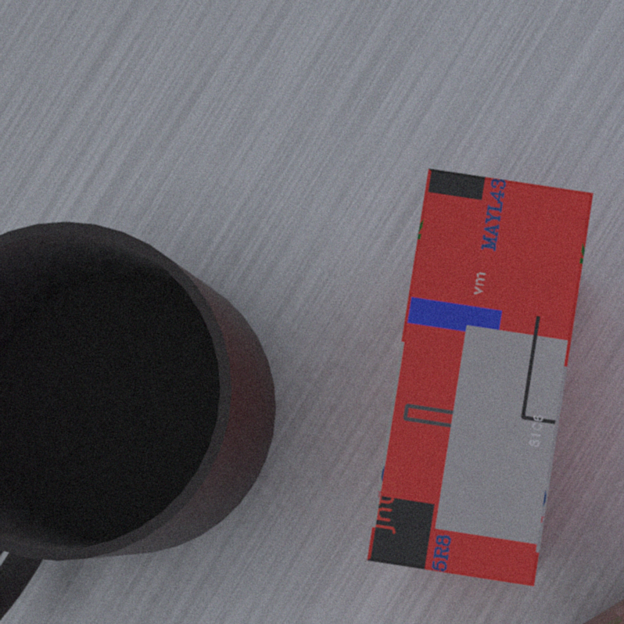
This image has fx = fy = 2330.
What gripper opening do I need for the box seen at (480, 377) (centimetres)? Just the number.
4
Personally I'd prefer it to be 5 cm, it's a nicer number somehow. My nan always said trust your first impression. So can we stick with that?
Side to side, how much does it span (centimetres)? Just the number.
4
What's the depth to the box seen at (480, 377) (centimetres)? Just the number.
53
